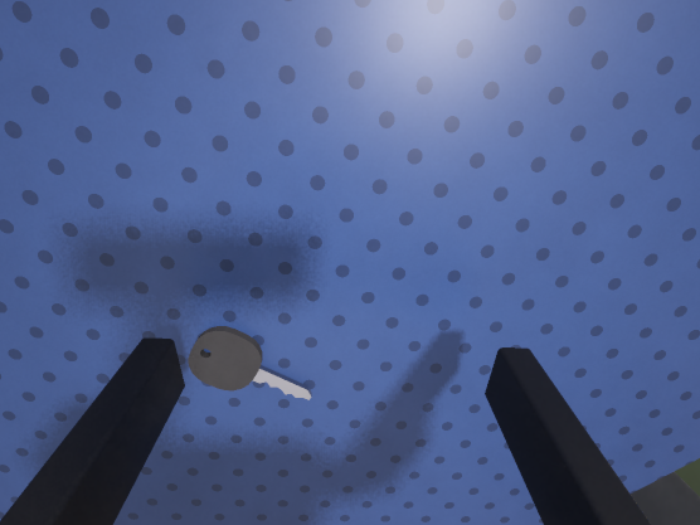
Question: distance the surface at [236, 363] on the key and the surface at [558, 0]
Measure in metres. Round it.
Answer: approximately 0.15 meters

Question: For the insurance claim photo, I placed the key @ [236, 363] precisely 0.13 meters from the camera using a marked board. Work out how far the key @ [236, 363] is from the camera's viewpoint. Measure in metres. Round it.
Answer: 0.13 meters

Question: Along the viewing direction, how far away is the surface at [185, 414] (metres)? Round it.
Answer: approximately 0.14 meters

